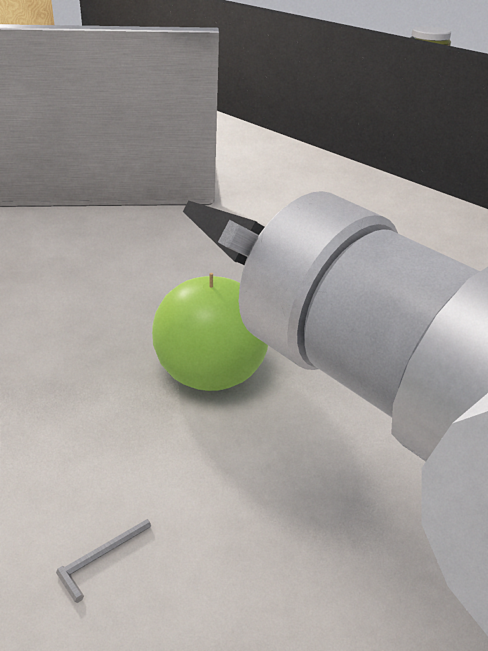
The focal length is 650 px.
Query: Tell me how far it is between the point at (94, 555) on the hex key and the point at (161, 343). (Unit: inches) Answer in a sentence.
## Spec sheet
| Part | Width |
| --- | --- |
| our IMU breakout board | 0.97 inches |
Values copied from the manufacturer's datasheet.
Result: Taking depth into account, the point at (94, 555) on the hex key and the point at (161, 343) are 5.7 inches apart.
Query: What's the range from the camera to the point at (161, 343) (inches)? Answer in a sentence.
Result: Seen from the camera, the point at (161, 343) lies at a depth of 17.1 inches.
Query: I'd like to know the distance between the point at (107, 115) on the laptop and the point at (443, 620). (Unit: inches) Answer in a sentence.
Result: From the point at (107, 115) on the laptop to the point at (443, 620) it is 20.7 inches.
